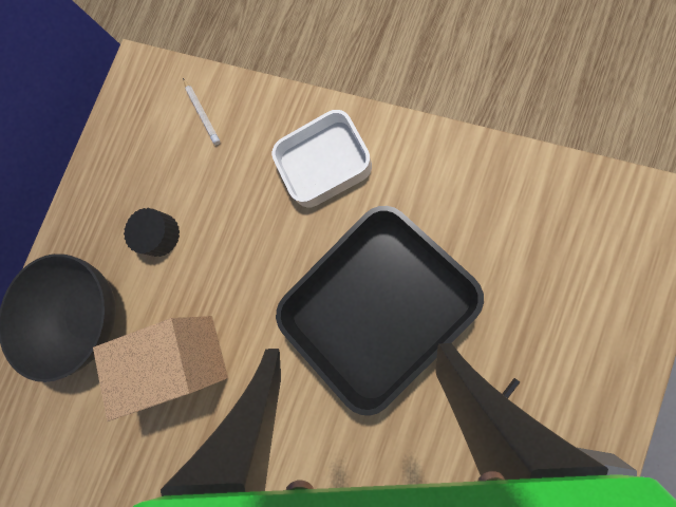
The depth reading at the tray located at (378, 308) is 0.382 m.
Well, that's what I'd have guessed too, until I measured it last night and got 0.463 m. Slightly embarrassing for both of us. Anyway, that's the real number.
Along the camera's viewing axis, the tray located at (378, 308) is 0.463 m out.
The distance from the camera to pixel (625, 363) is 0.406 m.
